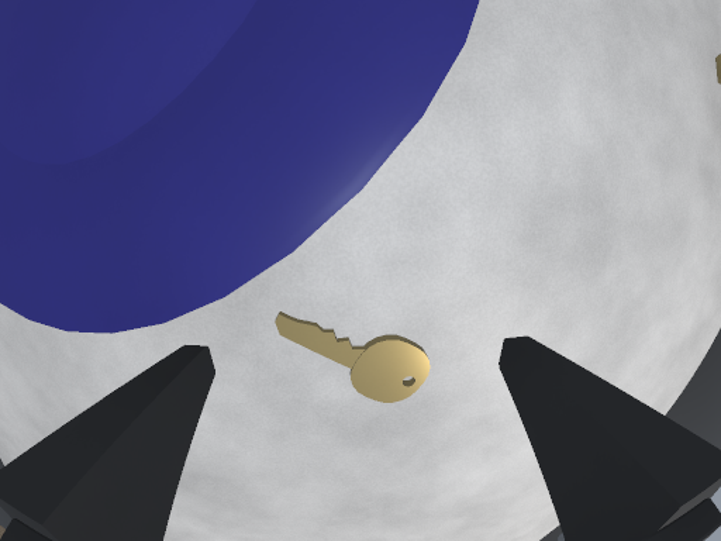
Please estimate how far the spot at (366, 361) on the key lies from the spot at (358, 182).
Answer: about 0.053 metres
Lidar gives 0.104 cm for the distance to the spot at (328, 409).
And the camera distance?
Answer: Roughly 0.104 metres. The 0.104 cm figure must have the wrong number or unit.
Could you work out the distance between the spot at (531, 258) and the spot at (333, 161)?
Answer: about 0.064 metres
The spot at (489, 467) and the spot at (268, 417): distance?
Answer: about 0.097 metres
